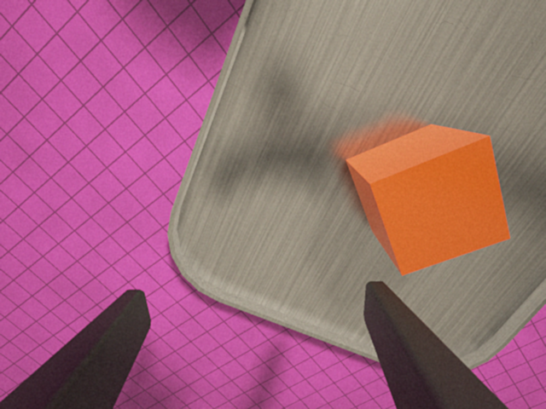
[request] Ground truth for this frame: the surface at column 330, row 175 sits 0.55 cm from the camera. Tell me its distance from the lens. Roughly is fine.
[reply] 0.55 cm can't be right. It looks like about 15 cm.
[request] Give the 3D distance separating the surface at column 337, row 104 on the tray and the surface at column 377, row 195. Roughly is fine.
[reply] 5 cm
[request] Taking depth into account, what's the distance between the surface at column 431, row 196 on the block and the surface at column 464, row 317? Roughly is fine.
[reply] 11 cm
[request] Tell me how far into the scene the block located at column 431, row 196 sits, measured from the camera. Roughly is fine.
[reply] 11 cm
